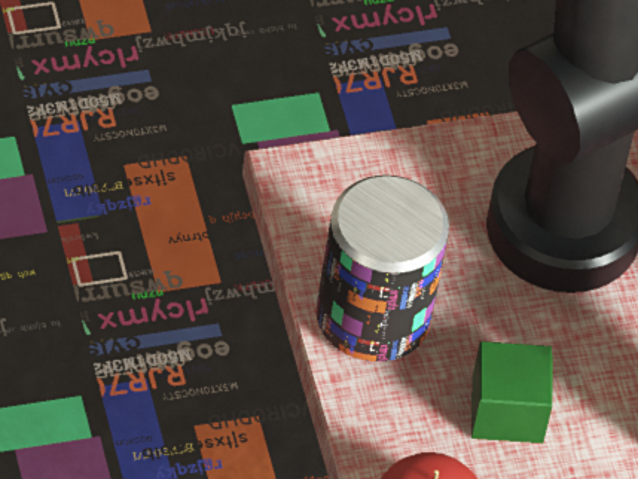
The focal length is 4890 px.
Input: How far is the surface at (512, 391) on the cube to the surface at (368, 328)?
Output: 0.1 m
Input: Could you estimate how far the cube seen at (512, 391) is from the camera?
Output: 3.06 m
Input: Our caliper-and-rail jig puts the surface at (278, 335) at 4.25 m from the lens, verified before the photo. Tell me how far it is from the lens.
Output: 4.25 m
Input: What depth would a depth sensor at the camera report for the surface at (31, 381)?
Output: 4.2 m
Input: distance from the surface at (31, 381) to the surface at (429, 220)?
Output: 1.2 m
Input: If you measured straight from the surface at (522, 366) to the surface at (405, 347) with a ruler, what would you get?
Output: 0.08 m
